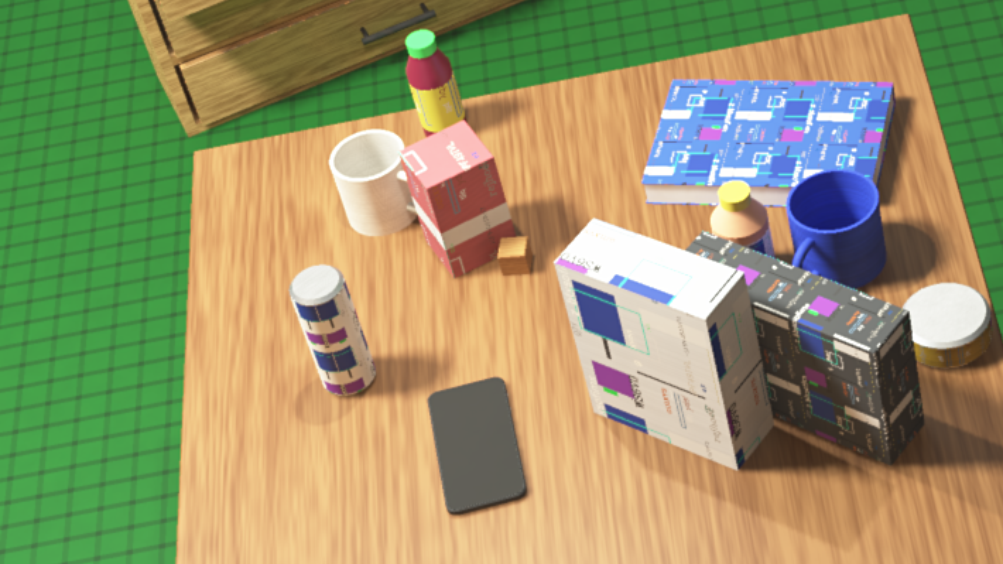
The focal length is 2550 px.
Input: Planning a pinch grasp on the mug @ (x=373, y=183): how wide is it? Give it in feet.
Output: 0.2
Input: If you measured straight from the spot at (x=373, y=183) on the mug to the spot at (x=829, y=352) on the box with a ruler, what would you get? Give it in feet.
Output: 1.9
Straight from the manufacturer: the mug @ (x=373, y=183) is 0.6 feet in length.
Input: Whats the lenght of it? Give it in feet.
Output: 0.6
